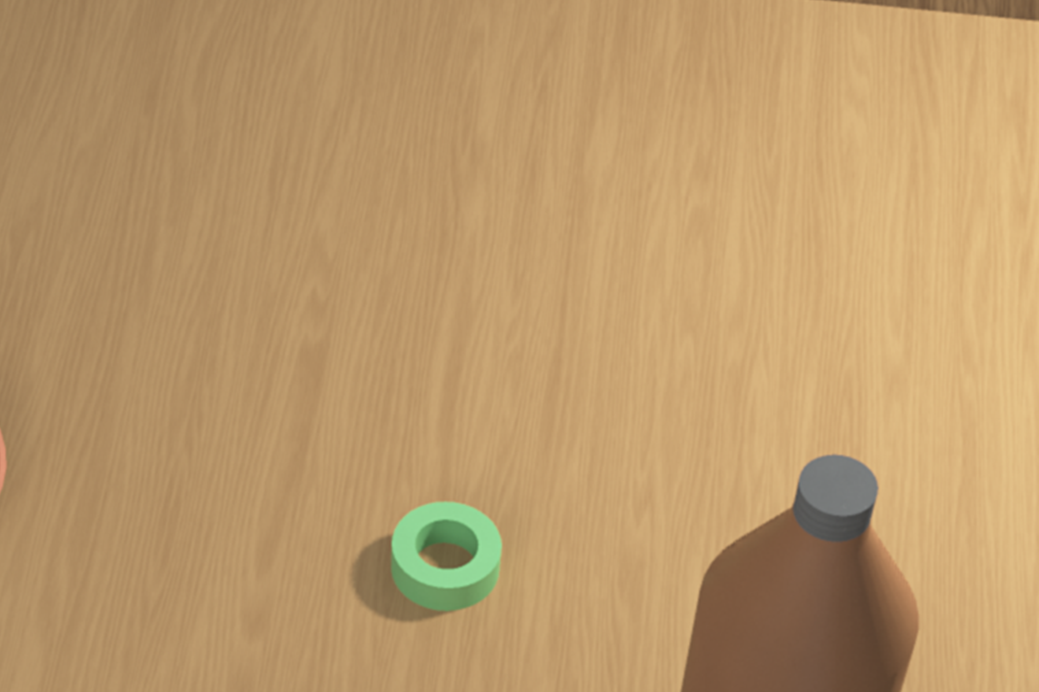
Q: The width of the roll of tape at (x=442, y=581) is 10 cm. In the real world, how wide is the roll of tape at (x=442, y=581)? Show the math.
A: Physical size: about 10.0 cm (your figure)
There's nothing to calculate: the width is 10.0 cm.
